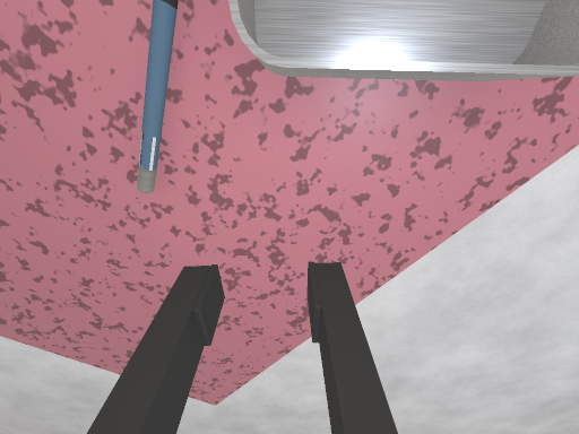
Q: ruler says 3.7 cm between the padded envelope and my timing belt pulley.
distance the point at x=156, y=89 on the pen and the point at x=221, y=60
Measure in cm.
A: about 3 cm
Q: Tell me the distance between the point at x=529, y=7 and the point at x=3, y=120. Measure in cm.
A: about 23.3 cm
